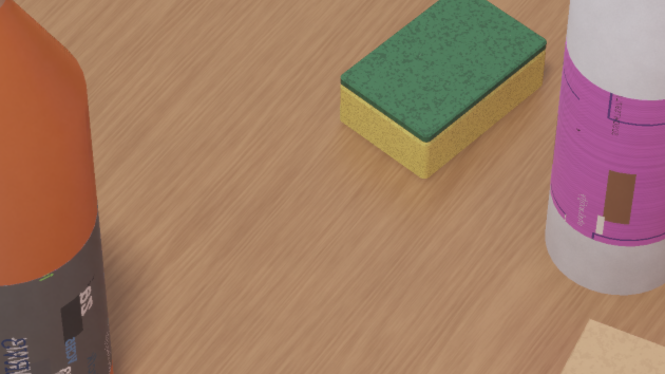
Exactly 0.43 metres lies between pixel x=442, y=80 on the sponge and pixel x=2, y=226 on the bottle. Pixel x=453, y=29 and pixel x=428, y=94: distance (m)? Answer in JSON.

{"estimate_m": 0.063}

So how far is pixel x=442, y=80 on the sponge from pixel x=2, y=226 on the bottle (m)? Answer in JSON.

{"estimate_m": 0.43}

